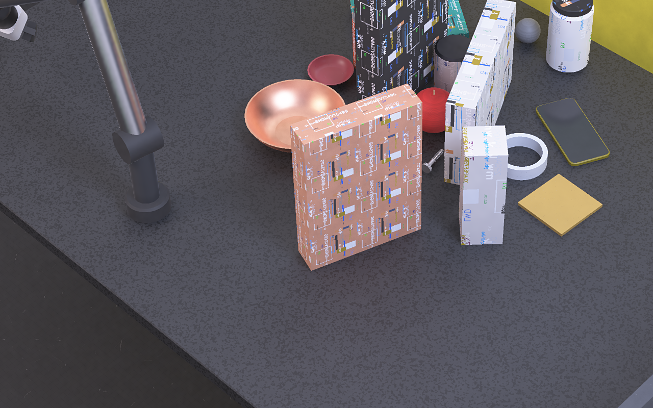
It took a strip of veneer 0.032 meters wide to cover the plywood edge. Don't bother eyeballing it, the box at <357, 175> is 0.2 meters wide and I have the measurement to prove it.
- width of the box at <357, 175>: 0.2 meters
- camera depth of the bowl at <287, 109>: 2.7 meters
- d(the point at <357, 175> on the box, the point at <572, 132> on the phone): 0.5 meters
